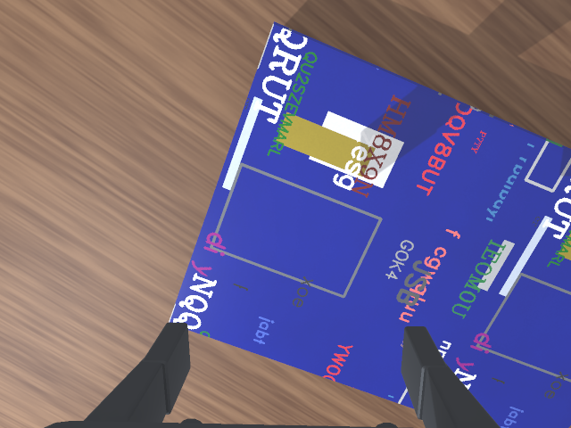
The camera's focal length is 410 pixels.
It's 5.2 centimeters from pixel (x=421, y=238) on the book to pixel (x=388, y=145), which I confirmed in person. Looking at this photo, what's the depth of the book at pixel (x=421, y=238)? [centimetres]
21.4
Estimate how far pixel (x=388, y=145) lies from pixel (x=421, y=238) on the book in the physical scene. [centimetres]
5.2
